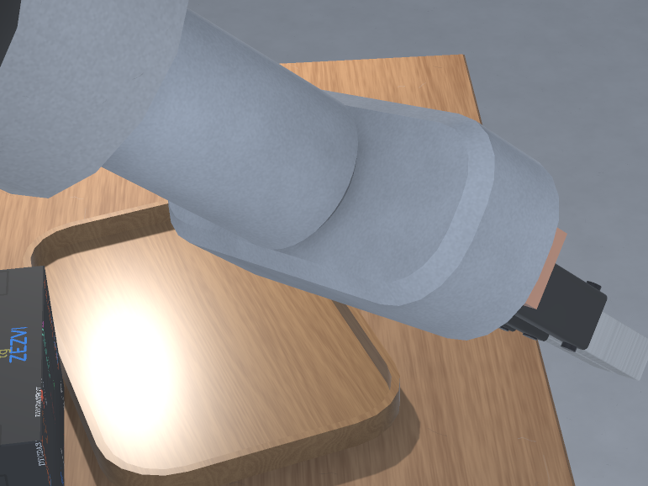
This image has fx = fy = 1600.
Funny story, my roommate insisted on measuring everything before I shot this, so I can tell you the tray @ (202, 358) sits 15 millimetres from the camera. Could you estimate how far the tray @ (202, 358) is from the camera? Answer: I think there's been a mix-up: it looks like 1040 millimetres, not 15 millimetres.
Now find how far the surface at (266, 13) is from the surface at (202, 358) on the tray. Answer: Approximately 1800 millimetres
